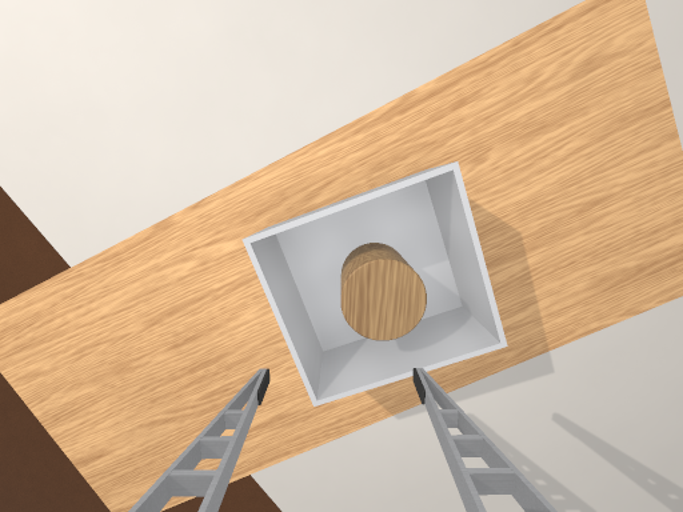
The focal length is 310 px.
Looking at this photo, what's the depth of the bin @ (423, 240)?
Somewhere near 249 mm.
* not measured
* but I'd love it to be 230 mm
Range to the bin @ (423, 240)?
Maybe 249 mm.
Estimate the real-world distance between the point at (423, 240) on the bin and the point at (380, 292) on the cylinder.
~79 mm
